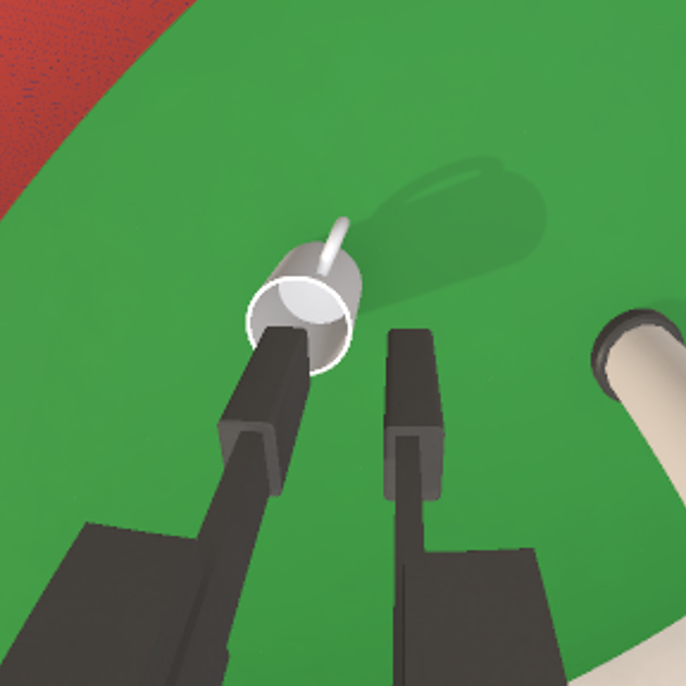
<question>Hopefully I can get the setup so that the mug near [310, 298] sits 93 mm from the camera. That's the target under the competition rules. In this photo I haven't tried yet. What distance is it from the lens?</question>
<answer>498 mm</answer>
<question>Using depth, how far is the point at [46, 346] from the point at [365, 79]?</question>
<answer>411 mm</answer>
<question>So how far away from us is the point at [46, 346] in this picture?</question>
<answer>553 mm</answer>
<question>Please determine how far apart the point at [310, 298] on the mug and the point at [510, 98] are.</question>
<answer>237 mm</answer>
